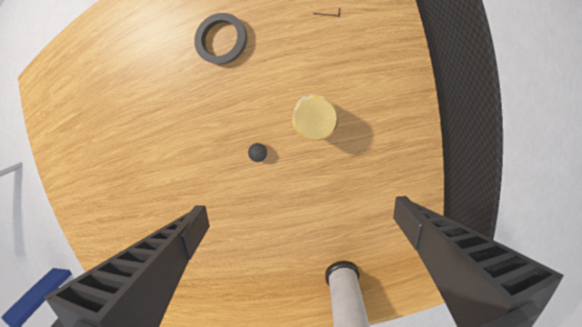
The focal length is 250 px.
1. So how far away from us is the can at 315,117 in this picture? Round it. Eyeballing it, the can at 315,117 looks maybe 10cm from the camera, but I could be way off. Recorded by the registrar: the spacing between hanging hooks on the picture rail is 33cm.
The range from the camera to the can at 315,117 is 38cm.
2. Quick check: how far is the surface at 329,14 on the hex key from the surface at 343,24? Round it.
A straight line from the surface at 329,14 on the hex key to the surface at 343,24 would be 3cm long.
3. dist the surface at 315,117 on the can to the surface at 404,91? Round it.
The surface at 315,117 on the can and the surface at 404,91 are 23cm apart.
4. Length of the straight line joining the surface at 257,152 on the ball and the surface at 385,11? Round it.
Between the surface at 257,152 on the ball and the surface at 385,11, the distance is 39cm.
